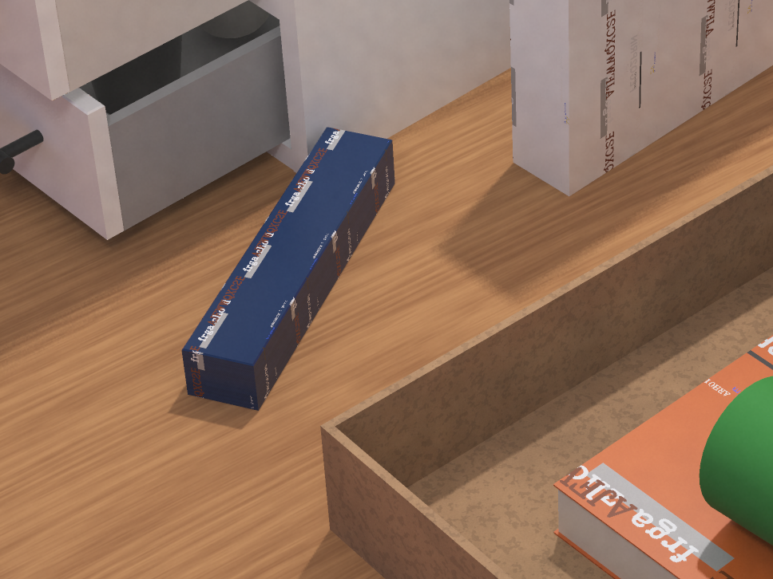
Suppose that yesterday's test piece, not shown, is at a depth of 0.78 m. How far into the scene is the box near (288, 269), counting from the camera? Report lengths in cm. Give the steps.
Physical size ≈ 5.3 cm
Edge pixels: (251, 243), (330, 291)
Size in pixels = √((330 − 251)² + (291 − 243)²) = 92 px
Focal length ≈ 2560 px
Distance = focal length × physical size / size in pixels = 2560 × 5.3 / 92 = 147.5 cm
